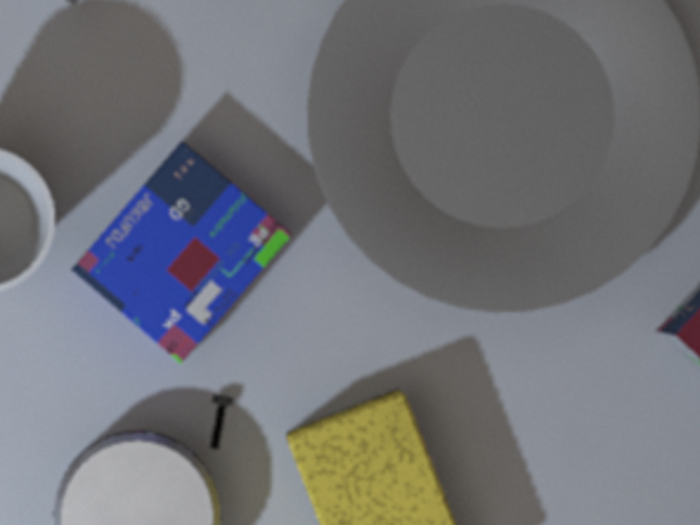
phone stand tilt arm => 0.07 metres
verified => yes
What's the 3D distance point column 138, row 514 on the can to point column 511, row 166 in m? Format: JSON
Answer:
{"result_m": 0.26}
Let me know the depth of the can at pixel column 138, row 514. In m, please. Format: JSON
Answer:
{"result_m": 2.11}
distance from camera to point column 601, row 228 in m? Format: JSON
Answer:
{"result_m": 2.14}
